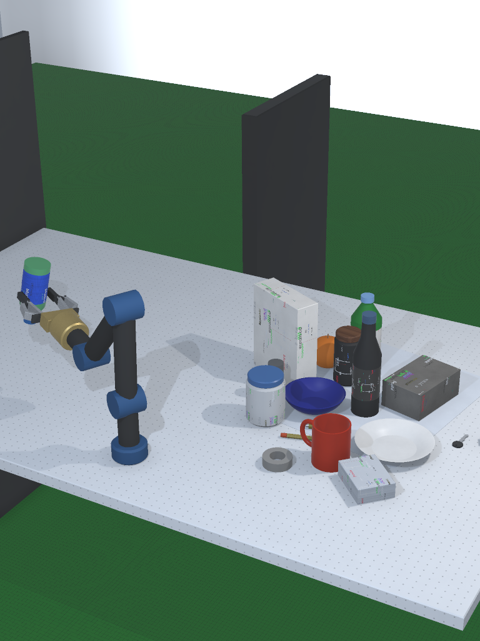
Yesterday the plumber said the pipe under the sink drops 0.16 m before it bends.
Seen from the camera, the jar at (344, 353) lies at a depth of 2.56 m.
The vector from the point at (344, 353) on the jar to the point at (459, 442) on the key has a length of 0.33 m.
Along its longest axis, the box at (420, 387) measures 0.17 m.
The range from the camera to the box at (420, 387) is 2.47 m.
